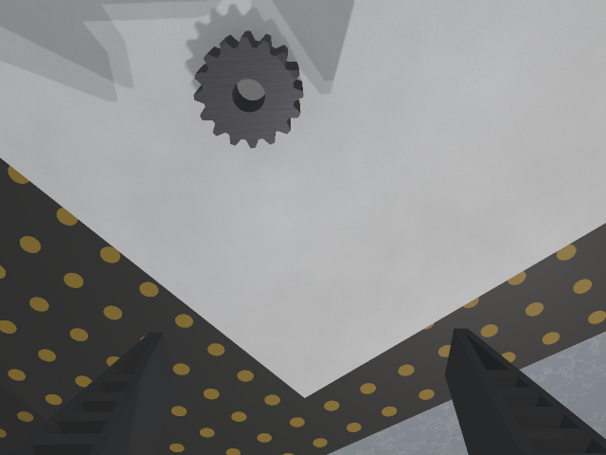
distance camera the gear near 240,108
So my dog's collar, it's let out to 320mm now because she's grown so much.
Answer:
163mm
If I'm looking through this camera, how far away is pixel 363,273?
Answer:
221mm
